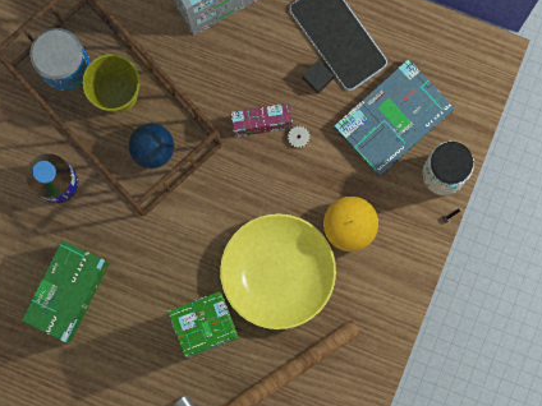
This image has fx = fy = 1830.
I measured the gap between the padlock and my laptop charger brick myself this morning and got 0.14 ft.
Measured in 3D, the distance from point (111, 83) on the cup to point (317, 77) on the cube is 1 ft.
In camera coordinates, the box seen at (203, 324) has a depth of 8.3 ft.
